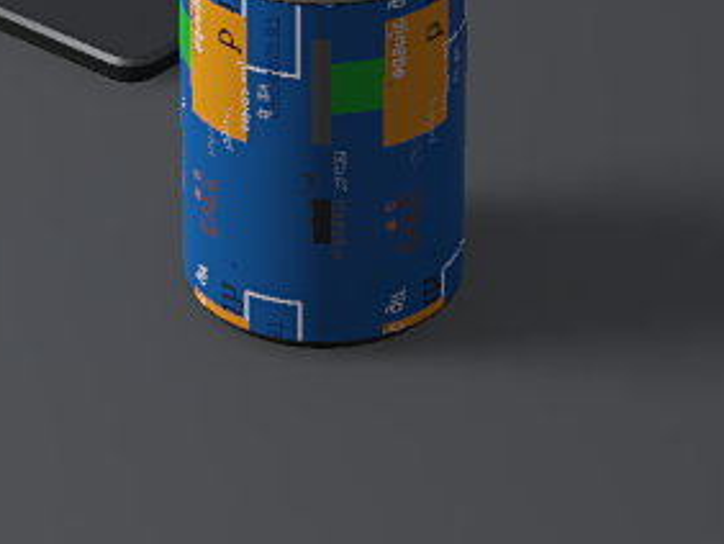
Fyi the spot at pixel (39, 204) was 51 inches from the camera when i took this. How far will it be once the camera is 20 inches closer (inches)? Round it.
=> 31 inches.
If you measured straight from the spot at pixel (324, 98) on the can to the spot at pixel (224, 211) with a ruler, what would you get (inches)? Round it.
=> Roughly 2 inches.
